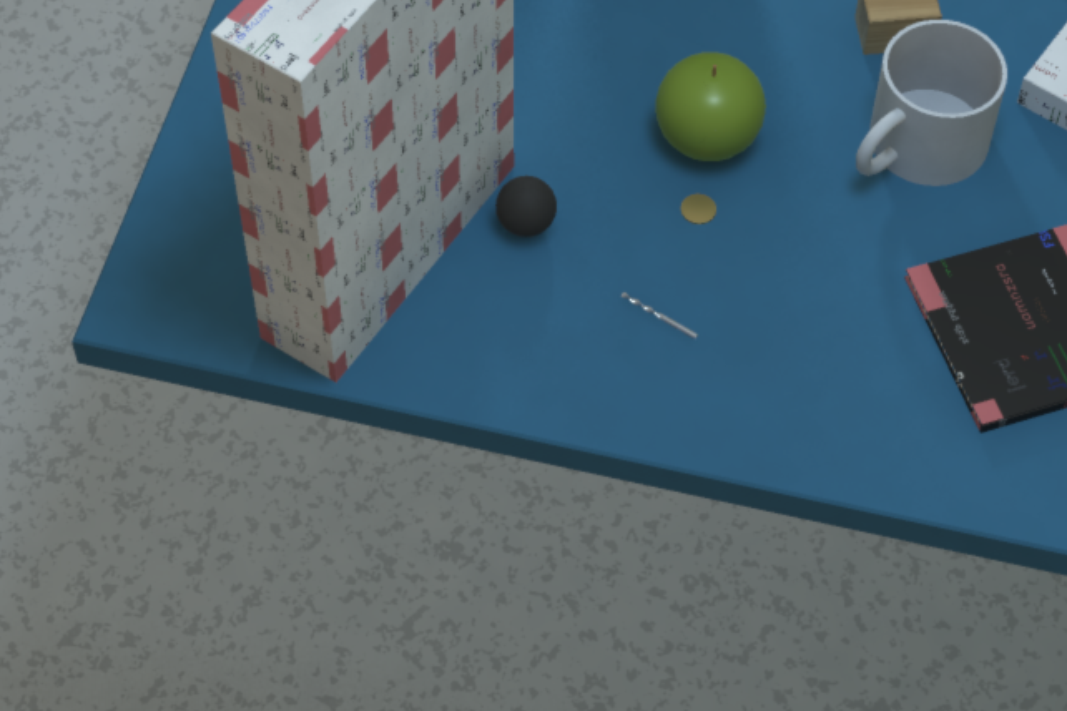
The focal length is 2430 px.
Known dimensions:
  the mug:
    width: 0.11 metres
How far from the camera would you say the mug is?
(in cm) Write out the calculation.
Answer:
Physical span ~ 11.0 cm, as given
Opposite edges: (878, 89), (995, 121)
Span in the image = sqrt((995 - 878)**2 + (121 - 89)**2) = 121 px
Distance = focal length * physical span / span in the image = 2430 * 11.0 / 121 = 220.9 cm
